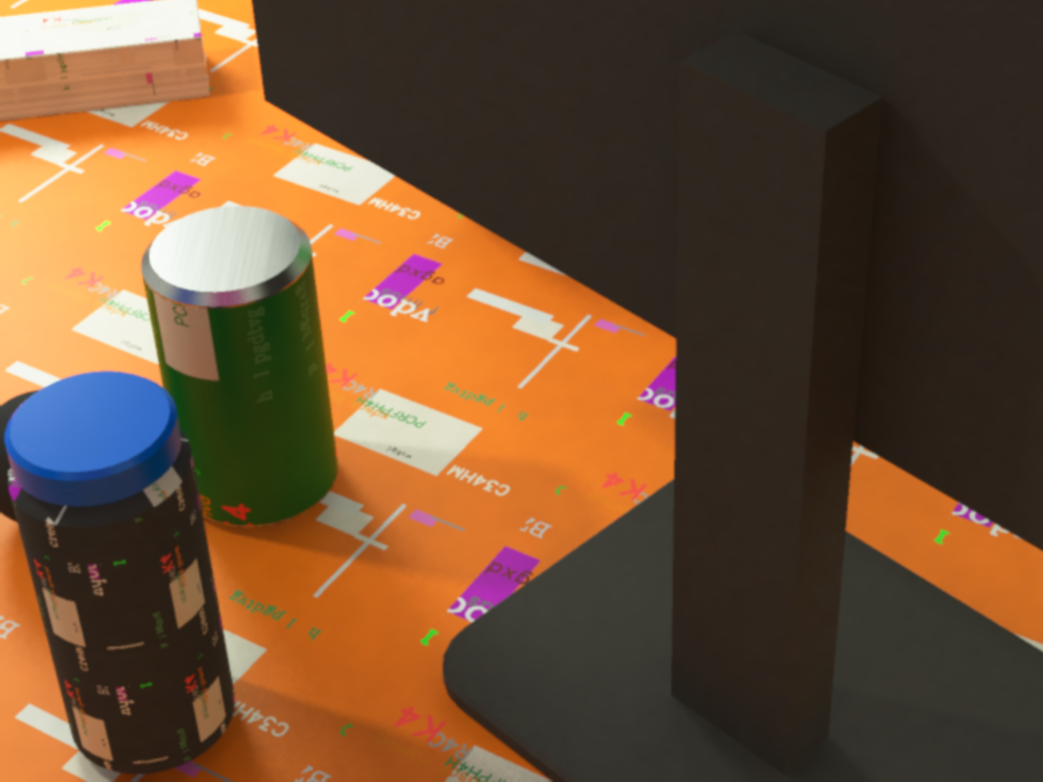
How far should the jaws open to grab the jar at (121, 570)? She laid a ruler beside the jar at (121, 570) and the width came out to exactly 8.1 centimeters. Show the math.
Physical size: about 8.1 cm (as stated)
So the width is 8.1 cm.
